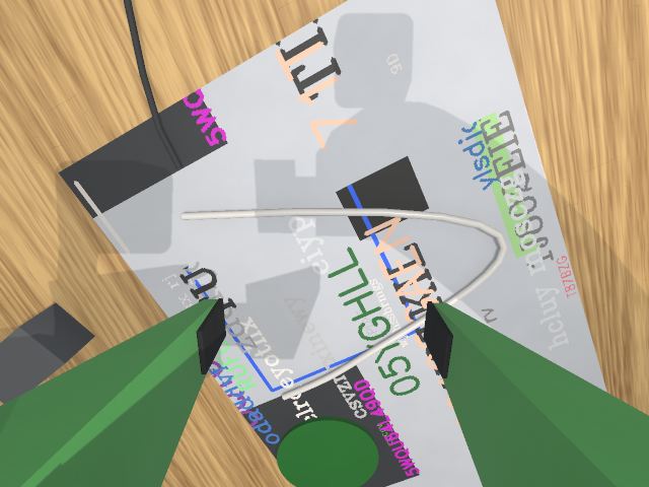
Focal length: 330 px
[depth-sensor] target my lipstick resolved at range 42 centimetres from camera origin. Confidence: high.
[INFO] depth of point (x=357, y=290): 25 centimetres.
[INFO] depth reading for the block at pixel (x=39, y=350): 23 centimetres.
